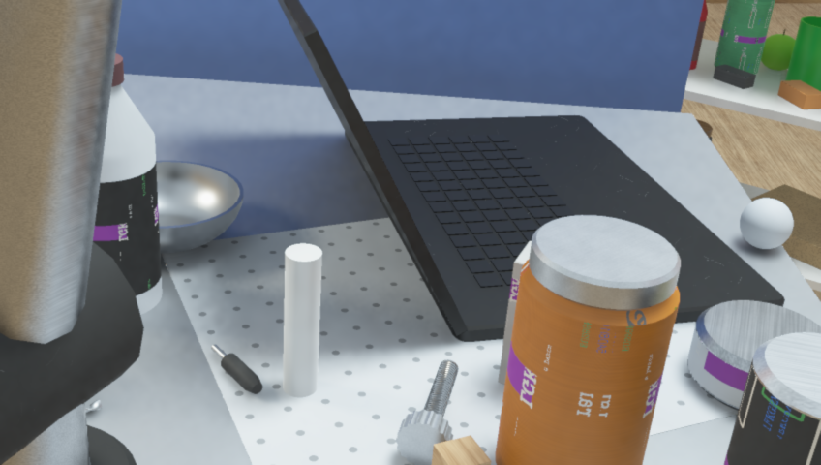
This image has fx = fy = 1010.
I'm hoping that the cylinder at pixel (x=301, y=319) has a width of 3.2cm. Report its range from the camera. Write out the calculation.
Actual size ≈ 1.9 cm
Endpoints: (284, 320), (318, 320)
Size in pixels = 318 - 284 = 34 px
Depth = focal length × actual size / size in pixels = 1010 × 1.9 / 34 = 56.4 cm
